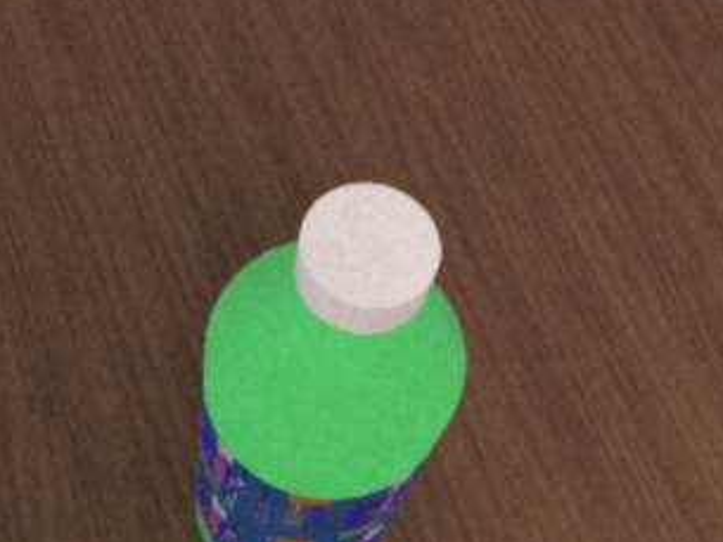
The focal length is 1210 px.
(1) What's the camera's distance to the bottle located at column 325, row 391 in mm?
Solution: 278
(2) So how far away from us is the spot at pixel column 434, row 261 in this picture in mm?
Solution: 257
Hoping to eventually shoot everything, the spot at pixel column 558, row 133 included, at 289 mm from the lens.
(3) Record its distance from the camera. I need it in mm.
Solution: 514
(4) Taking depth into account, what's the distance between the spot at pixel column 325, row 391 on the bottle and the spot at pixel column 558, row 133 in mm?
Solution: 268
